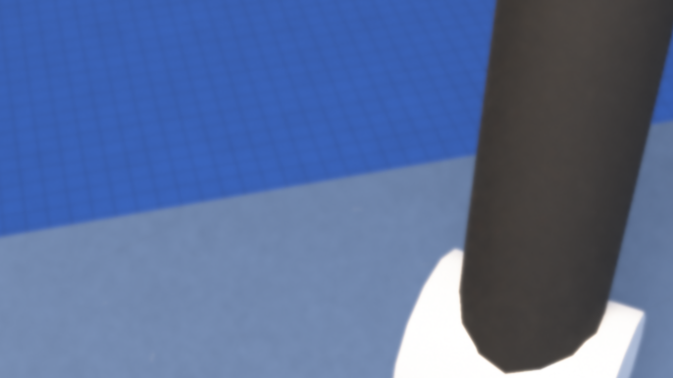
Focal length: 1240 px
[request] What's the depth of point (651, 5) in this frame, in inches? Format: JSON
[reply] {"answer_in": 14.6}
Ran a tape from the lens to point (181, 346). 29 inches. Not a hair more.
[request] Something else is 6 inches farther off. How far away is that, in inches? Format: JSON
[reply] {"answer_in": 35}
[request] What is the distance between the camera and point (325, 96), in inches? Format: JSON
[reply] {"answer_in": 85.7}
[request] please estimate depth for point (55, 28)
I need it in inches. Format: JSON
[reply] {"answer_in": 91.6}
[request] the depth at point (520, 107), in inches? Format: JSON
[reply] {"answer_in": 15.6}
